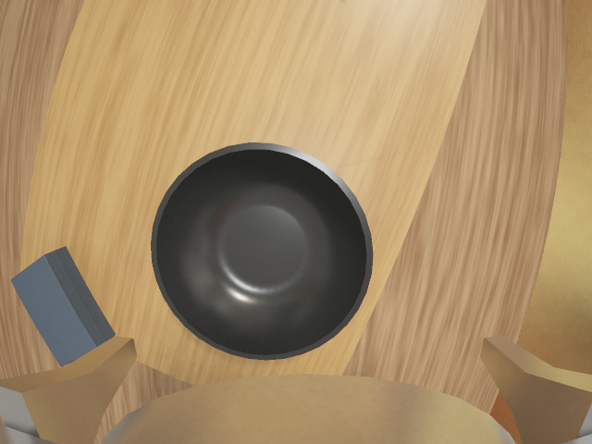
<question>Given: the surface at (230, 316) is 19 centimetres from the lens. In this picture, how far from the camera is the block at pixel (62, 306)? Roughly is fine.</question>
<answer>About 19 centimetres</answer>
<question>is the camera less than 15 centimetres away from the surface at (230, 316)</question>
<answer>No</answer>
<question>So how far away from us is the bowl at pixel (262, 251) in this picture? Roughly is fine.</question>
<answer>About 19 centimetres</answer>
